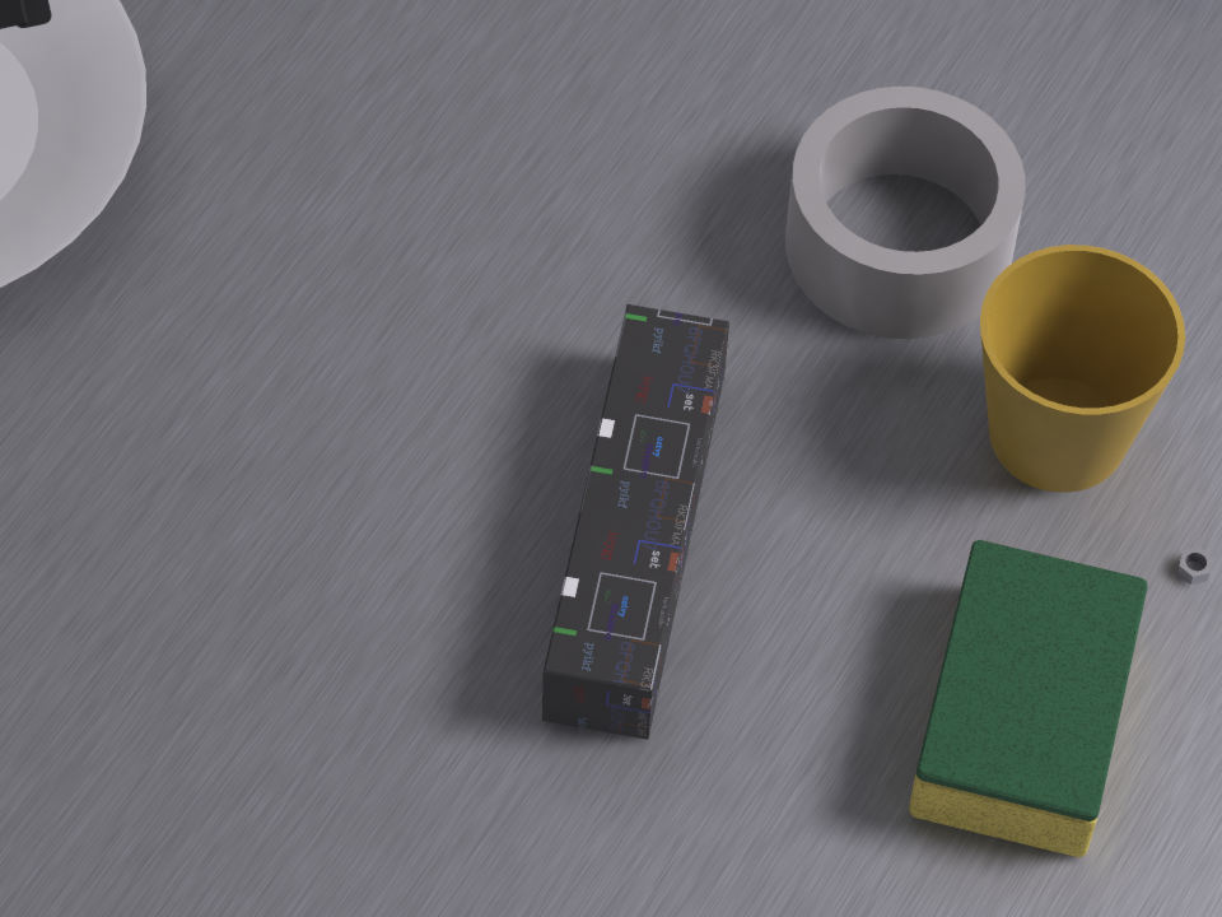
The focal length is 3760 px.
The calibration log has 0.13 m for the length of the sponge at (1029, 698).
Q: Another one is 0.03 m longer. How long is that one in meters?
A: 0.16 m
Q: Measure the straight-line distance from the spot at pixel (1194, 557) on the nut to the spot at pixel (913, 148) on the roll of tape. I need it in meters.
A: 0.25 m
